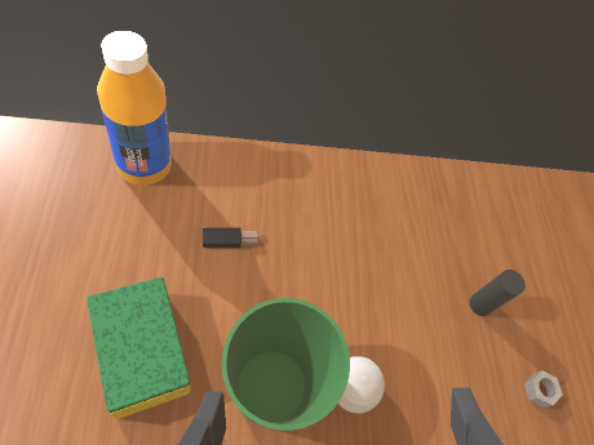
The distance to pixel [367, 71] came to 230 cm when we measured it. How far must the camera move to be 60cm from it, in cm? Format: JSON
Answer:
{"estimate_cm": 170}
